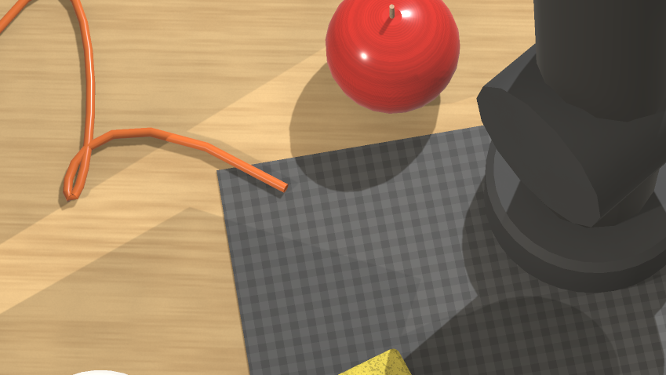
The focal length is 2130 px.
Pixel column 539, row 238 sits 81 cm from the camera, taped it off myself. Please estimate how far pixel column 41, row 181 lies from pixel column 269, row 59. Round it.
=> 11 cm.
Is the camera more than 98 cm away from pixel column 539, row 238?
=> No.
